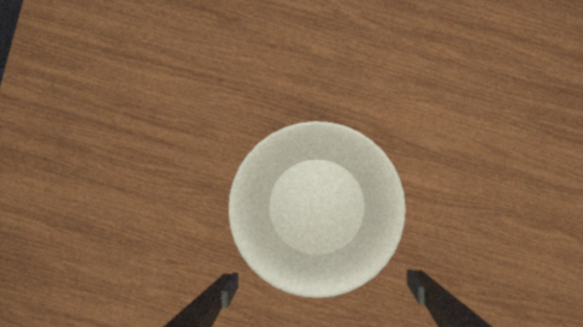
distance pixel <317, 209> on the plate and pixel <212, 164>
11.1 cm
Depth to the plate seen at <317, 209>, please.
35.3 cm
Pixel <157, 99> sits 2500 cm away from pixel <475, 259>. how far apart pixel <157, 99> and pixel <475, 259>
I think there's been a mix-up: it looks like 34.5 cm, not 2500 cm.
